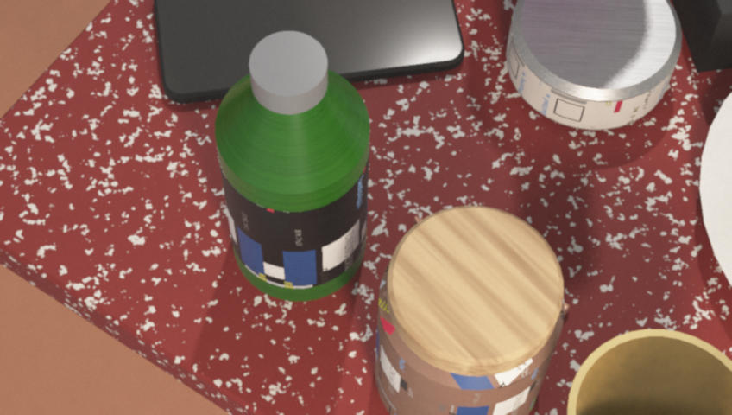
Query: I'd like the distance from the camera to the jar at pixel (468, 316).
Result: roughly 51 centimeters
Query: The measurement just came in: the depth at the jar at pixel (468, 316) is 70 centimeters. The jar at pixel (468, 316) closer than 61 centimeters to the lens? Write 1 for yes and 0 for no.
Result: 0
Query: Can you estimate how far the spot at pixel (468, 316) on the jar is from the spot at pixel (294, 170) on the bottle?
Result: roughly 12 centimeters
